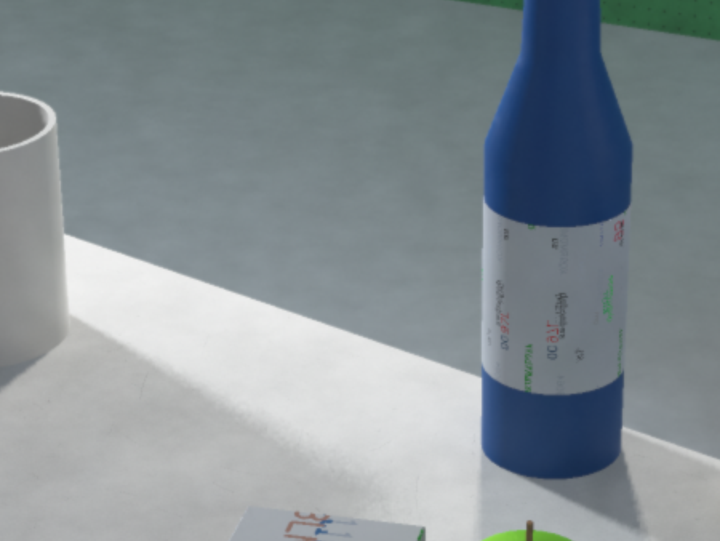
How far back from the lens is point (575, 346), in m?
0.963m
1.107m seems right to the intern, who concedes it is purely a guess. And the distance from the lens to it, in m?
0.963m
